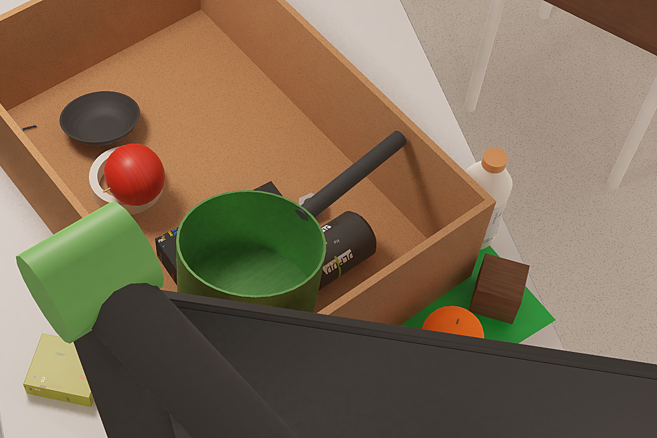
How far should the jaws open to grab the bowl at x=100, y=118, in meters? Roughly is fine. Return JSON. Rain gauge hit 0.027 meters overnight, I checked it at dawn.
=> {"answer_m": 0.1}
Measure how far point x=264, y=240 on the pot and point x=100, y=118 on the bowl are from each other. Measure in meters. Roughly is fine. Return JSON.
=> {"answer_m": 0.3}
